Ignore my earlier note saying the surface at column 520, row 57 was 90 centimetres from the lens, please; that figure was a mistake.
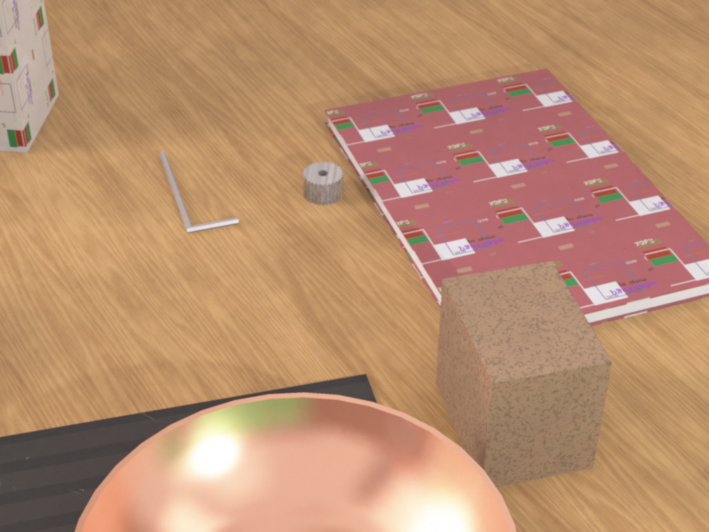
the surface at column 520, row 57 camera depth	93.1 centimetres.
